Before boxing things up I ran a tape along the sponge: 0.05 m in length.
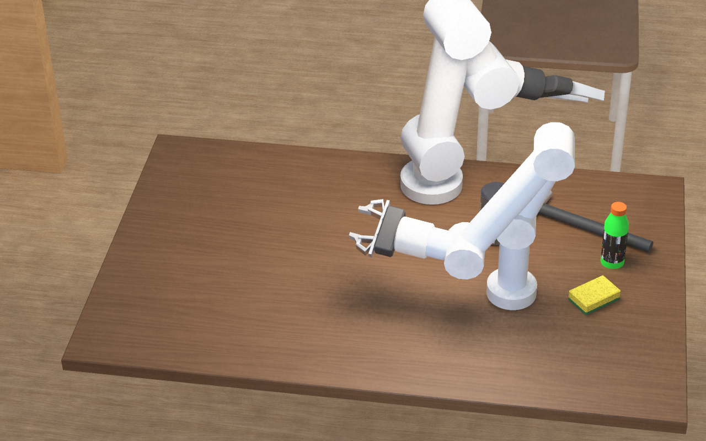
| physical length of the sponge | 0.05 m |
